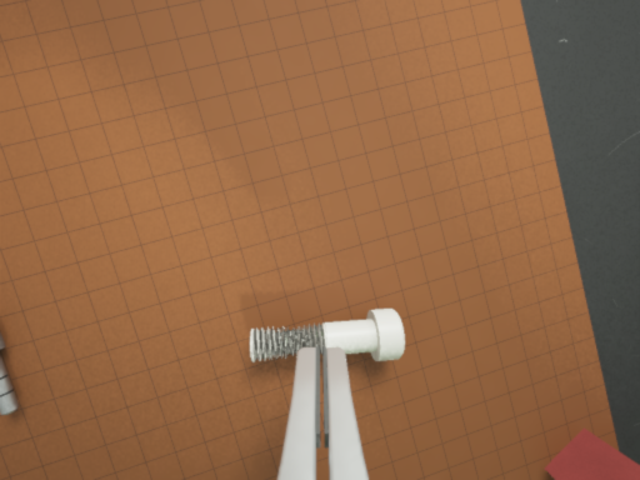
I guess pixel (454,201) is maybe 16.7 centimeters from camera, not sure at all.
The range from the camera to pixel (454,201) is 17.5 centimeters.
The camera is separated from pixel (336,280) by 16.9 centimeters.
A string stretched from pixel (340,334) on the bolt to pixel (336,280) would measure 2.9 centimeters.
